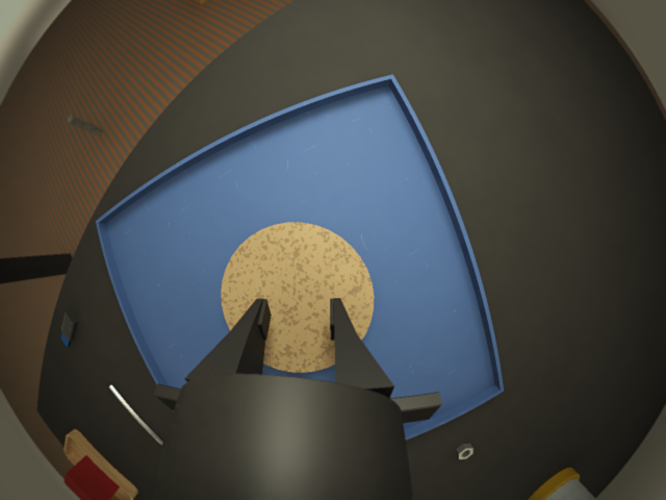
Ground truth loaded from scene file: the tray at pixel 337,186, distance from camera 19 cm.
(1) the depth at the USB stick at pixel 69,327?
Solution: Approx. 18.8 cm.
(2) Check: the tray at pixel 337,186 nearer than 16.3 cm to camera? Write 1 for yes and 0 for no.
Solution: 0
